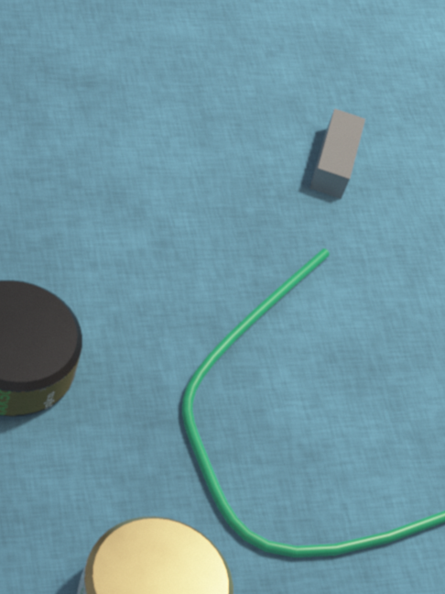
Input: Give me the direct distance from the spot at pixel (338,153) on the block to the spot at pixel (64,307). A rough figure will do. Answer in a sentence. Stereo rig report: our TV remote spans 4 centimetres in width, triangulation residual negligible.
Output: The spot at pixel (338,153) on the block and the spot at pixel (64,307) are 27 centimetres apart.
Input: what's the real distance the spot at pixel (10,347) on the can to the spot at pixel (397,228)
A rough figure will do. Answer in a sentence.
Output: Measured in 3D, the distance from the spot at pixel (10,347) on the can to the spot at pixel (397,228) is 33 centimetres.
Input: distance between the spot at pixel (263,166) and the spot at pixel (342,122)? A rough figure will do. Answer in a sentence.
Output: The spot at pixel (263,166) and the spot at pixel (342,122) are 7 centimetres apart.
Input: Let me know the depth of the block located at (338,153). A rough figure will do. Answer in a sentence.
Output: Along the camera's viewing axis, the block located at (338,153) is 116 centimetres out.
